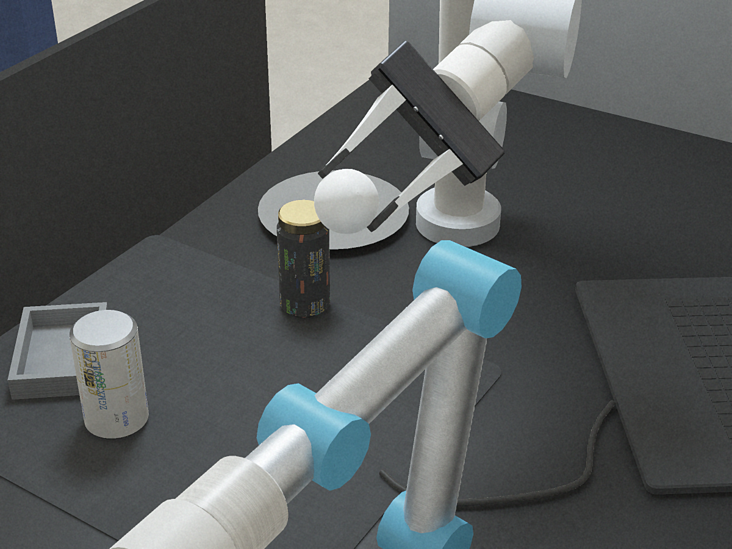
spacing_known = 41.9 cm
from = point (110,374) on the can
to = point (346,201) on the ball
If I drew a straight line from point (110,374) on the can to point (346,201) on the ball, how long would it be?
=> 41.9 cm
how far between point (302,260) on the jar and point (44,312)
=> 39.7 cm
